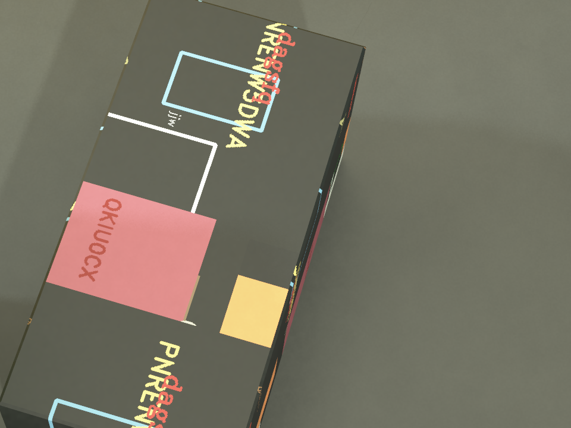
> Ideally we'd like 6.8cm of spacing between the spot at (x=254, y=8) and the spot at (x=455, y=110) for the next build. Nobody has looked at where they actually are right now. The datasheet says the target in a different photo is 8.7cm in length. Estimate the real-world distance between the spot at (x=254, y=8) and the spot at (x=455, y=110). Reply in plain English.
I get 7.6cm.
